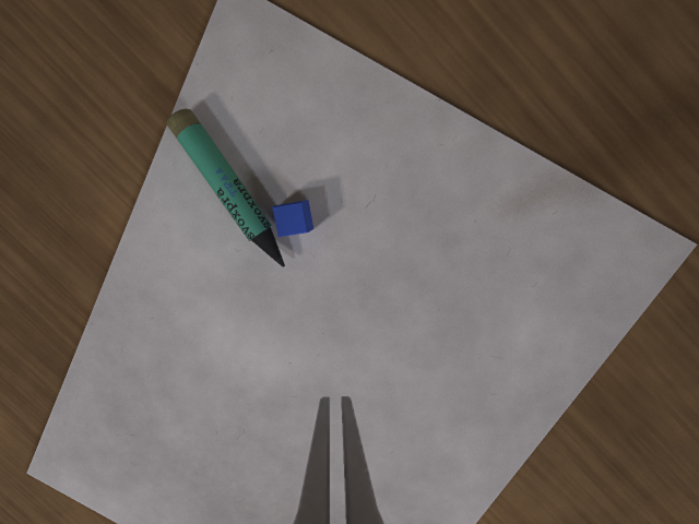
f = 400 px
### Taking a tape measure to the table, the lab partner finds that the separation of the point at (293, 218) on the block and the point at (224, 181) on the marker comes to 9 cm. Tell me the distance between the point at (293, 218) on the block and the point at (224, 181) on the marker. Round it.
9 cm.

